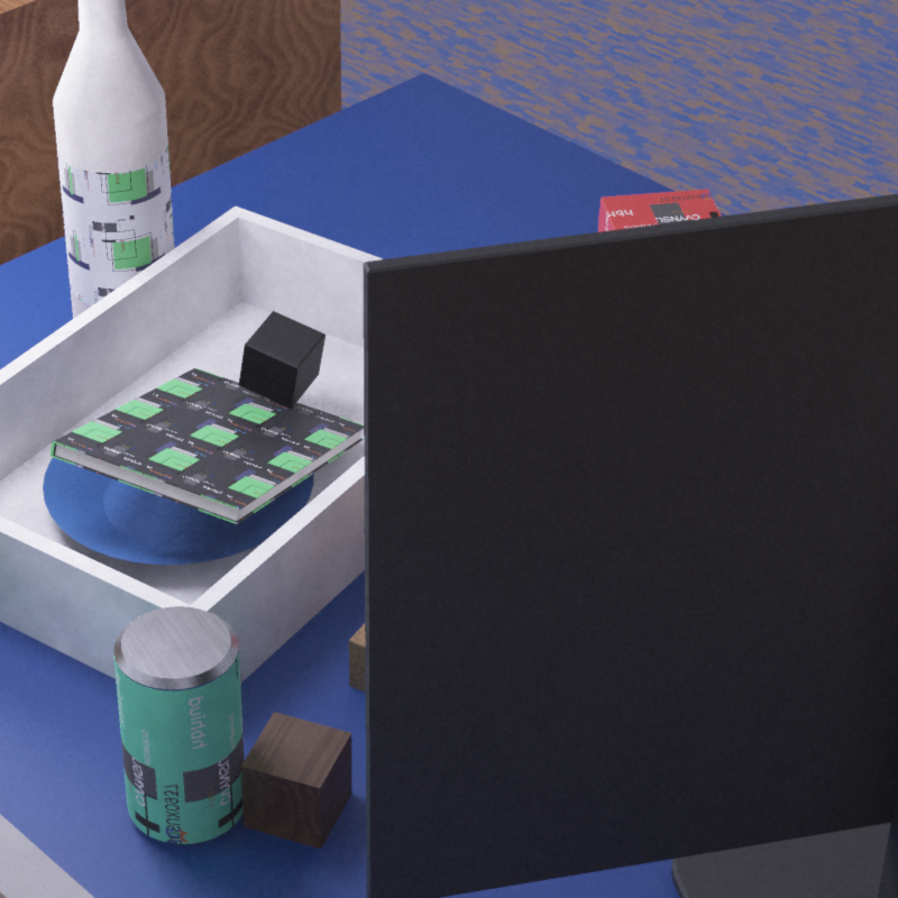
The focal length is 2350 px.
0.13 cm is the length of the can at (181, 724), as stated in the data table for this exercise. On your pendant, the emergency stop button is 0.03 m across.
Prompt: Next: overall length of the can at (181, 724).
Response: Roughly 0.13 m. The 0.13 cm figure must have the wrong number or unit.

